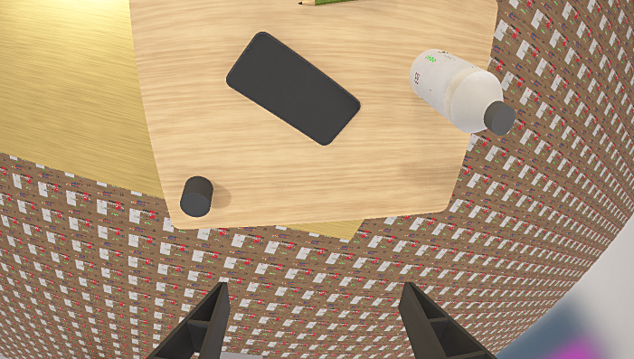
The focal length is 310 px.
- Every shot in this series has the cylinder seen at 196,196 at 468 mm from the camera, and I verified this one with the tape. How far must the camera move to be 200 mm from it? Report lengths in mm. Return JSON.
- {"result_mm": 268}
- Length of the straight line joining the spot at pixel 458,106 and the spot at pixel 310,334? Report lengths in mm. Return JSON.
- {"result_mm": 2966}
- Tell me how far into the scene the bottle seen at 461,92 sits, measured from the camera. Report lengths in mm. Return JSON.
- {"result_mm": 350}
